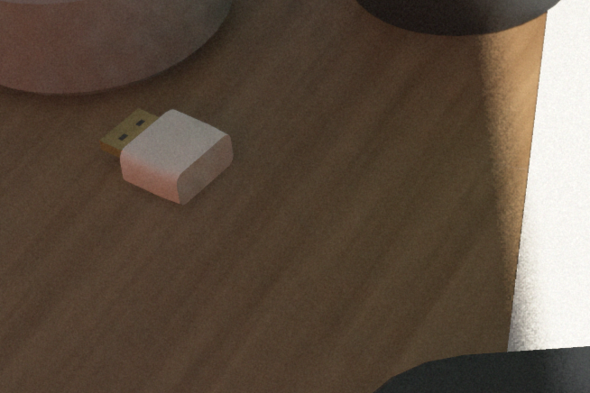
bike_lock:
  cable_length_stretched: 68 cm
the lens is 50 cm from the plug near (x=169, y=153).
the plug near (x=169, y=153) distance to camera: 50 cm
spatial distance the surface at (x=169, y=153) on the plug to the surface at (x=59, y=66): 4.3 cm
